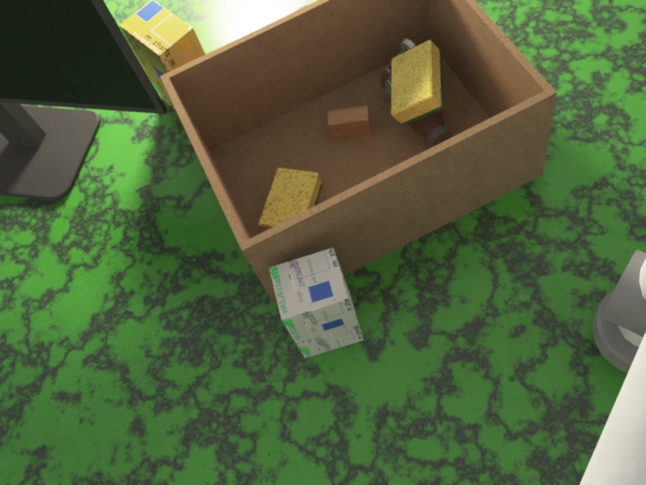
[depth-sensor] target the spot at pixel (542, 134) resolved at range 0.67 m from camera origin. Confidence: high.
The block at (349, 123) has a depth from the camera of 0.778 m.
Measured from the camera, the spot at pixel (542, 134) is 0.67 m away.
